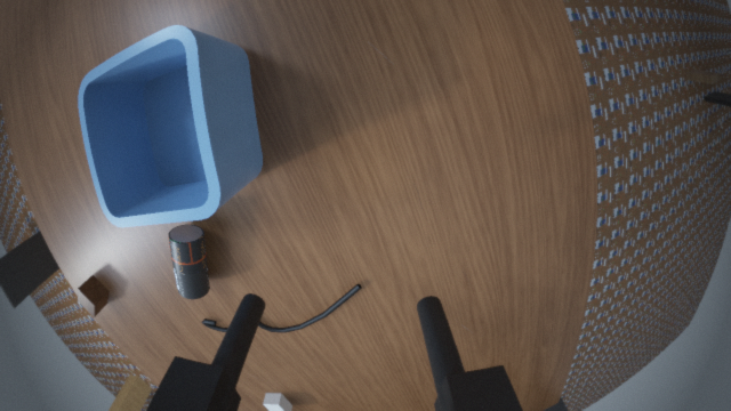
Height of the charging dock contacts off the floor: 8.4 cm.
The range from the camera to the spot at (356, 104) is 18.3 cm.
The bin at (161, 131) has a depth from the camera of 18 cm.
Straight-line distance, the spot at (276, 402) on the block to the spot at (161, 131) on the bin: 35.1 cm.
